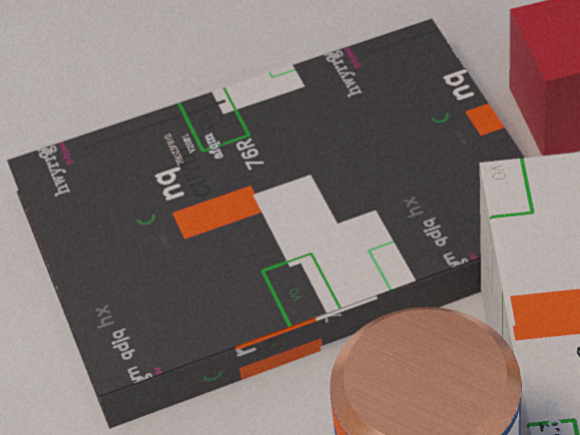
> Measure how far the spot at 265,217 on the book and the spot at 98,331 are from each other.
About 3.1 inches.
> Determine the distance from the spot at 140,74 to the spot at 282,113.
About 3.2 inches.
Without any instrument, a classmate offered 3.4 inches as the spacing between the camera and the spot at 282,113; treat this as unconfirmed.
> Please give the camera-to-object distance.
About 28.4 inches.
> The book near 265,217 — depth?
About 27 inches.
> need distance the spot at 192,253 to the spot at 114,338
About 1.8 inches.
